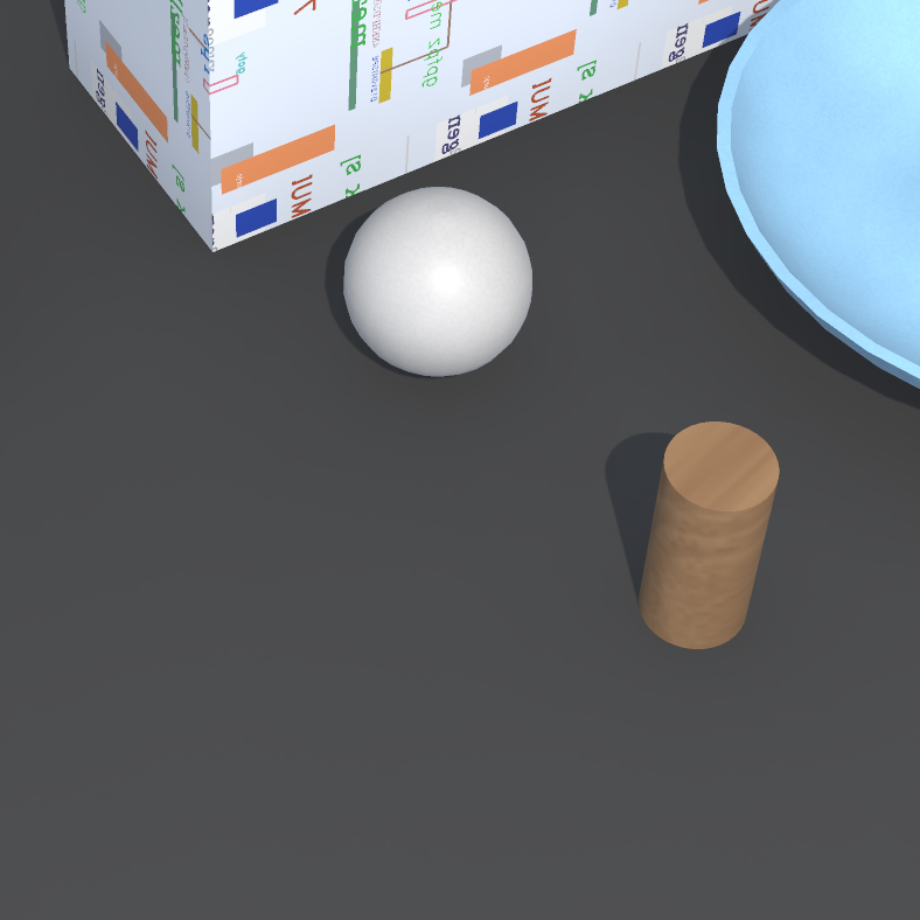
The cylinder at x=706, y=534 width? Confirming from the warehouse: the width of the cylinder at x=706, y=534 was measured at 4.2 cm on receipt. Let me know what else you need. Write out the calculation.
Actual size = 4.2 cm (given)
So the width is 4.2 cm.
